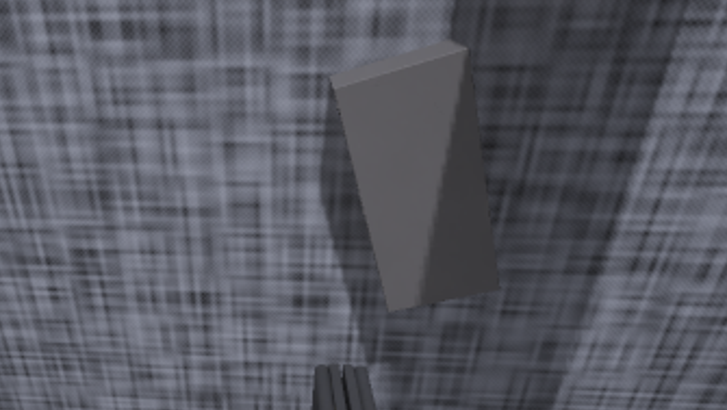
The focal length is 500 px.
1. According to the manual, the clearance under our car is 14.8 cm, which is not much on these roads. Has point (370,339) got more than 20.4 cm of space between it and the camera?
Yes
